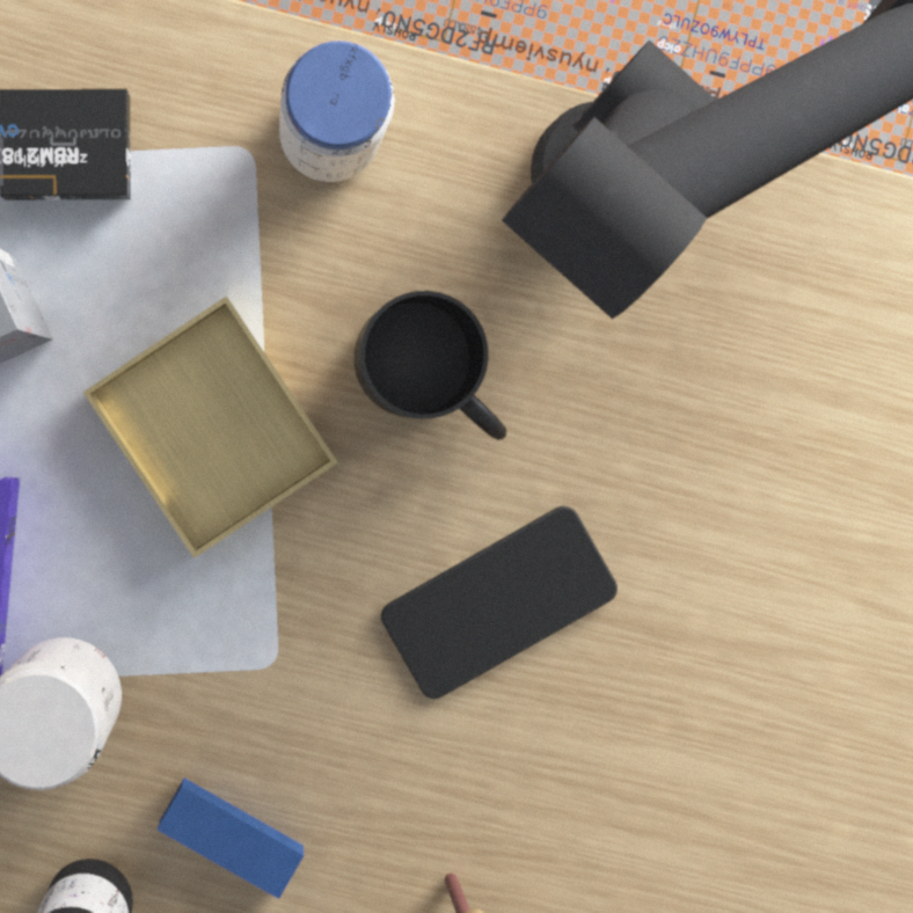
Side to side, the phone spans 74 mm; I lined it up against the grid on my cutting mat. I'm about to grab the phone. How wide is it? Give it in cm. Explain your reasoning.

Actual span = 7.4 cm (as stated)
So the width is 7.4 cm.
